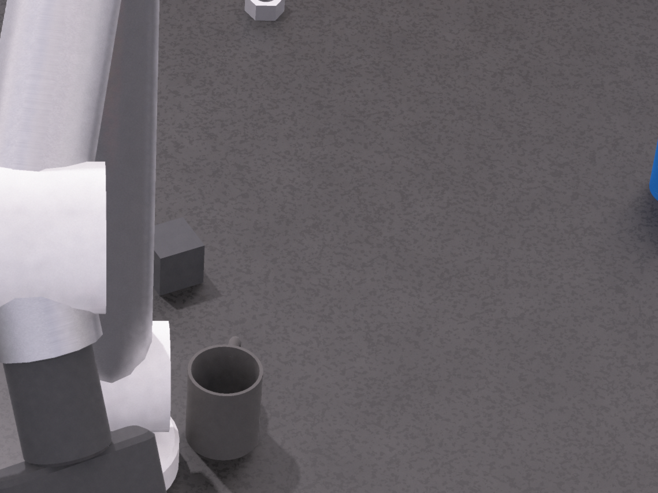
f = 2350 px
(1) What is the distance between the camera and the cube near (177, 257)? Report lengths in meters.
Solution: ~2.22 meters.
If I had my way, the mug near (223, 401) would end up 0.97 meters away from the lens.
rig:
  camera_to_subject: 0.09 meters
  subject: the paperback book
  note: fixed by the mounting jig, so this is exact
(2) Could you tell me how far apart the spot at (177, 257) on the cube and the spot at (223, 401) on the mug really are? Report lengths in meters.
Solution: ~0.23 meters.
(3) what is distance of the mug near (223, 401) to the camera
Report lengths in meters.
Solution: ~2.03 meters.
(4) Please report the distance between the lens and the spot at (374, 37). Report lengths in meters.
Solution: ~2.6 meters.
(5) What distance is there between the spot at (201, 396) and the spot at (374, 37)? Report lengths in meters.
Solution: ~0.68 meters.
